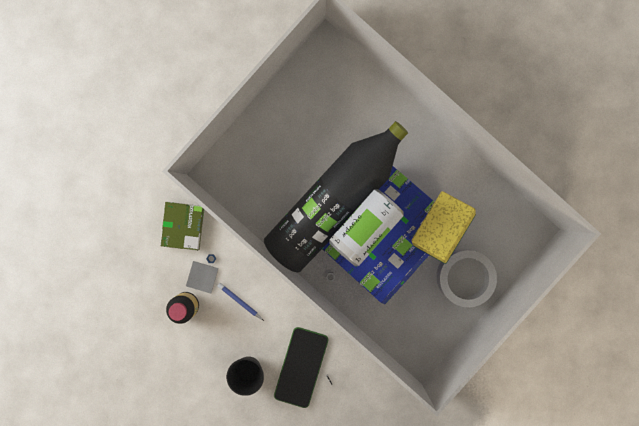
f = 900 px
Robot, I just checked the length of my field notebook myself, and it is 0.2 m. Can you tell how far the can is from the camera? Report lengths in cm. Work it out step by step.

True span: about 12.1 cm
Endpoints: (342, 254), (391, 200)
Apparent span = sqrt((391 - 342)^2 + (254 - 200)^2) = 73 px
Depth = focal length * true span / apparent span = 900 * 12.1 / 73 = 149.2 cm
